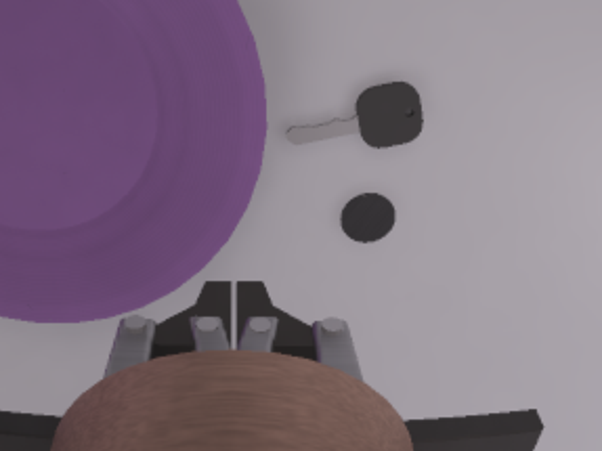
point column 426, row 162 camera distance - 0.294 m
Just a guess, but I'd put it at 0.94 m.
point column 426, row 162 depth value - 0.294 m
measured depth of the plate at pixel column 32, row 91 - 0.259 m
